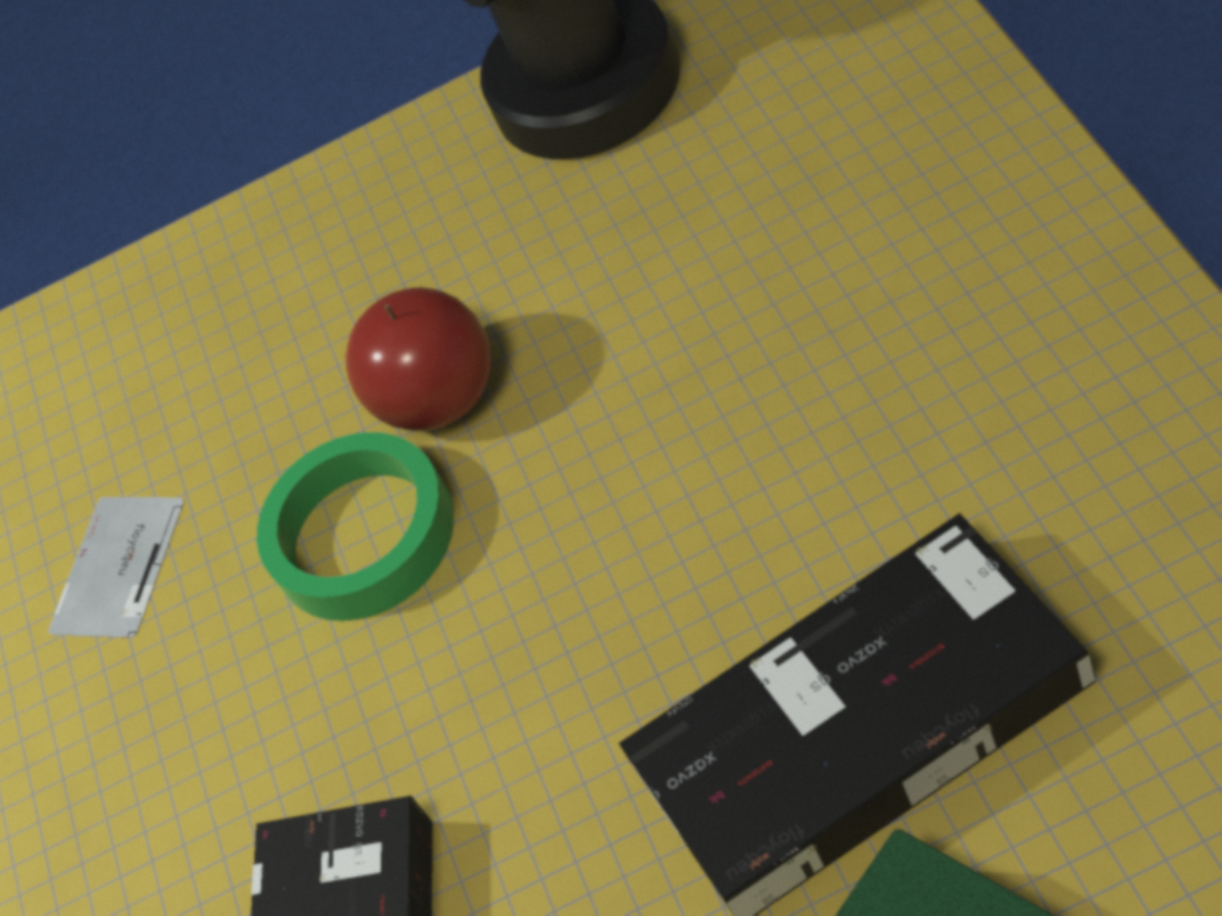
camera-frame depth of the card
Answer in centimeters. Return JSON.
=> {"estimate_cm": 112.3}
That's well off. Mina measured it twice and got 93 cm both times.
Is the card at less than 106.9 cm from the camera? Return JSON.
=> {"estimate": true}
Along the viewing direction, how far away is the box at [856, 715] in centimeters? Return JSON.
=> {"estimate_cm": 74.6}
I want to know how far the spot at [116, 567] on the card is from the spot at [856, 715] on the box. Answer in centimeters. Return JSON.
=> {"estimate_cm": 35.3}
